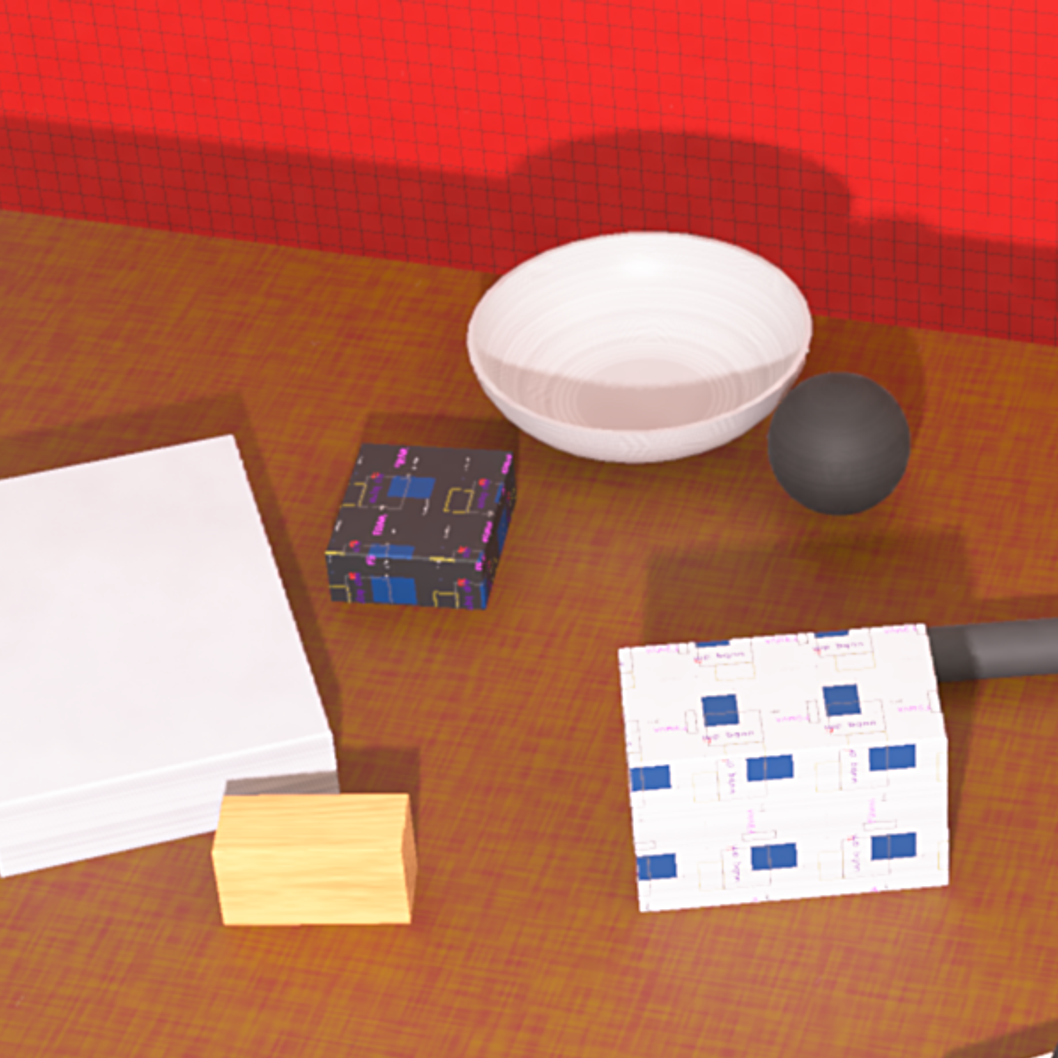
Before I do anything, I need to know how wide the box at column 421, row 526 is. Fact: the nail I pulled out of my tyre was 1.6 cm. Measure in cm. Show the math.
Depth ~ 185.7 cm
Edge pixels: (337, 521), (506, 531)
Span in the image = sqrt((506 - 337)**2 + (531 - 521)**2) = 169 px
Focal length ~ 4070 px
True span = depth * span in the image / focal length = 185.7 * 169 / 4070 = 7.7 cm
